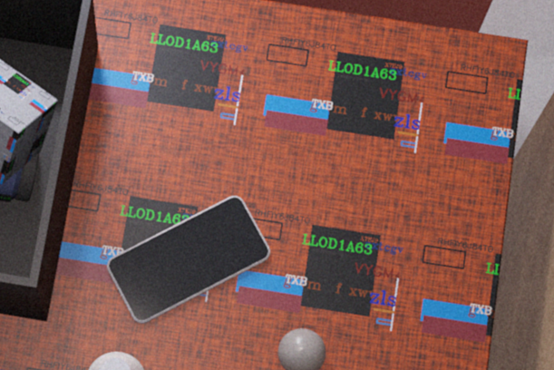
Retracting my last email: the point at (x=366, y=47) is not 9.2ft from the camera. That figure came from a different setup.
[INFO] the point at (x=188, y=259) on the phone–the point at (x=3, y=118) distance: 0.9ft.
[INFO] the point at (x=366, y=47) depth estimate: 7.2ft.
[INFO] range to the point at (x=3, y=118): 6.4ft.
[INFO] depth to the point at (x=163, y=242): 6.9ft.
